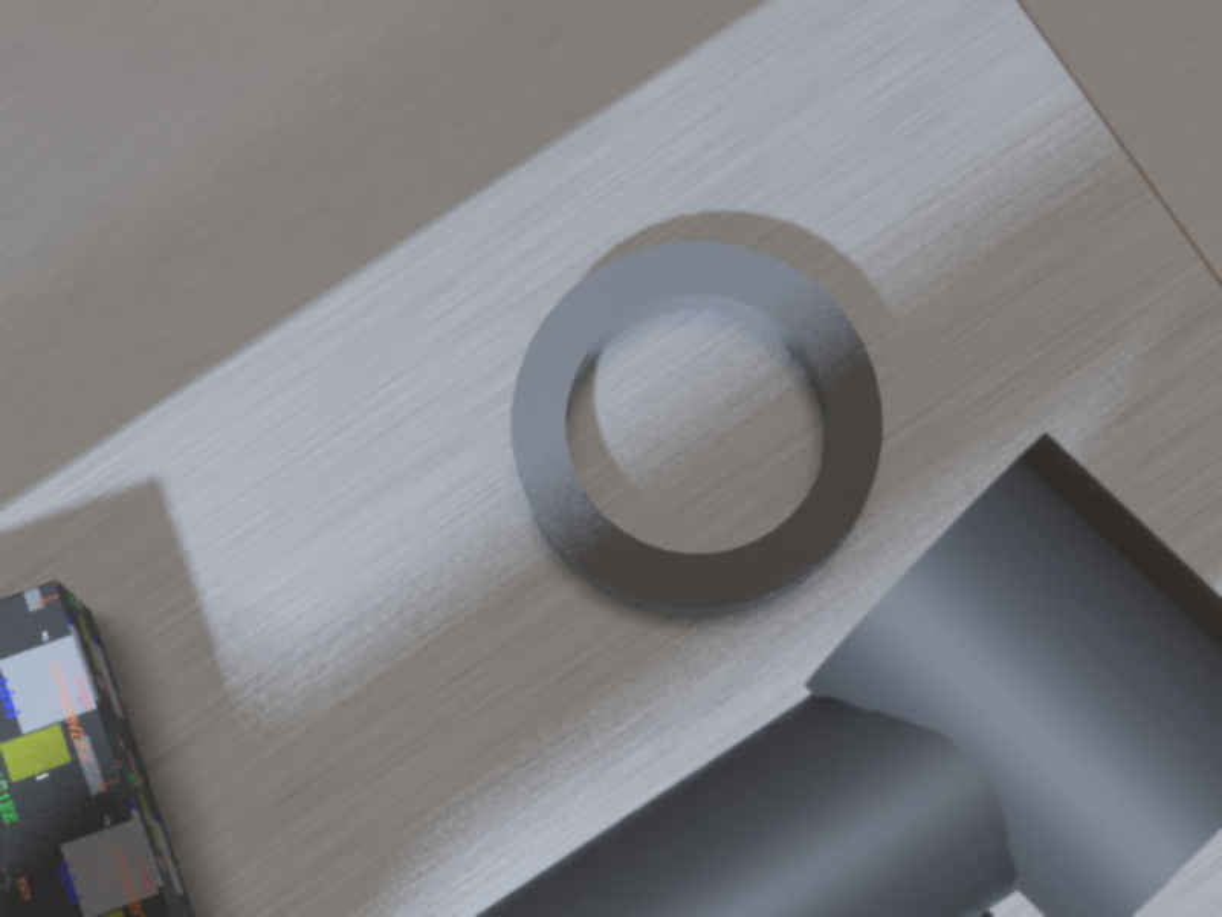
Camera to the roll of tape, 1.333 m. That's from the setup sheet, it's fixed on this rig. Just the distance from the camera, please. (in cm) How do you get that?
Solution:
Depth ≈ 133.3 cm (your figure)
Answer: 133.3 cm
